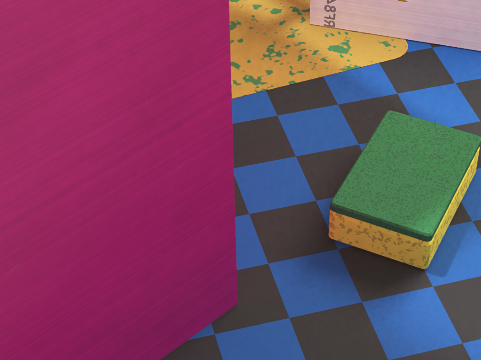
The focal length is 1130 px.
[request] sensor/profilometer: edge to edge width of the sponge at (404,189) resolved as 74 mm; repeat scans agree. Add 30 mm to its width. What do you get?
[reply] 104 mm
